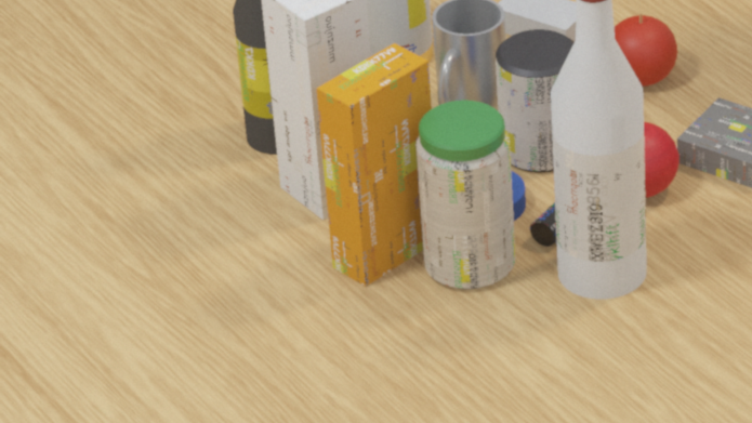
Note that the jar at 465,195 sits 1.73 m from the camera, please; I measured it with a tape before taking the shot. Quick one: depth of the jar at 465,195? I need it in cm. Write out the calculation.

Depth ≈ 173.0 cm (given)
There's nothing to calculate: the depth is 173.0 cm.
